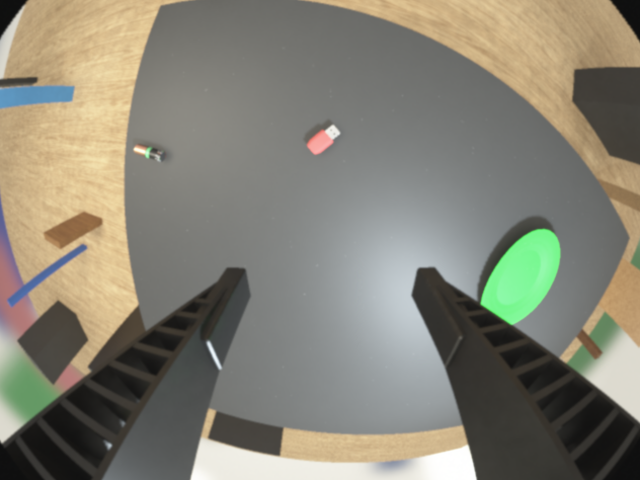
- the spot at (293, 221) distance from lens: 28 cm
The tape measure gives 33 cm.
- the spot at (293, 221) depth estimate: 33 cm
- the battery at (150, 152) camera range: 27.1 cm
